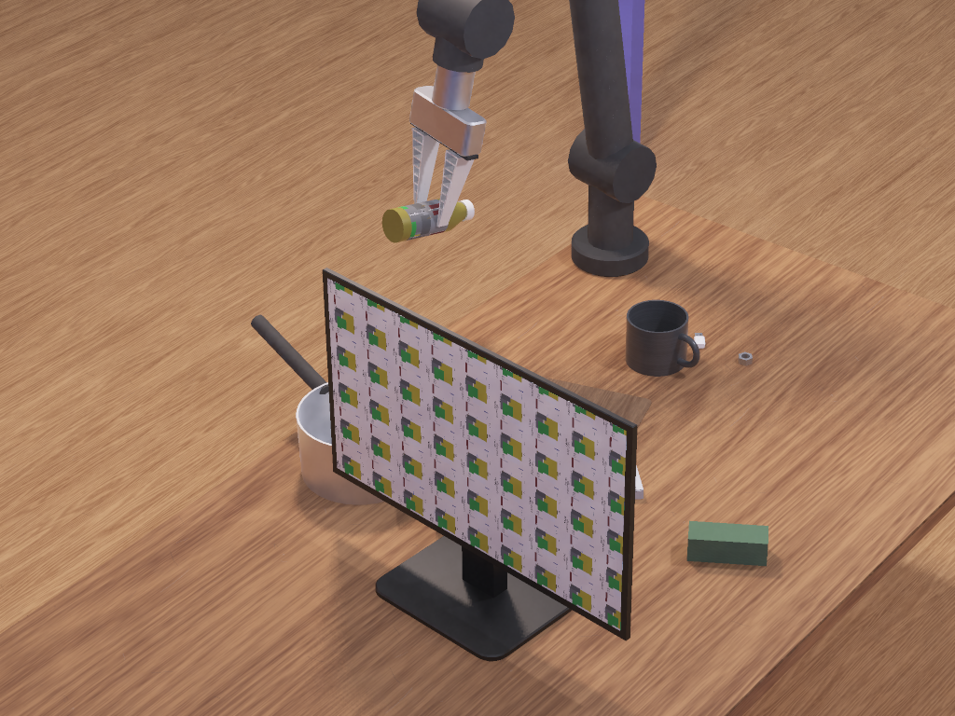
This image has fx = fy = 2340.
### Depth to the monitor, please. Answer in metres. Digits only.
2.86

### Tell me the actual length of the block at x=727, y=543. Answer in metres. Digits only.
0.1

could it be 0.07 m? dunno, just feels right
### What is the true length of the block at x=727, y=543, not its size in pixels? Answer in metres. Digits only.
0.1

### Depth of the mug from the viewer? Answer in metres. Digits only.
3.36

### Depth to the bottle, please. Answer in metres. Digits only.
3.32

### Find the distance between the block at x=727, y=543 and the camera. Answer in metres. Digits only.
3.01

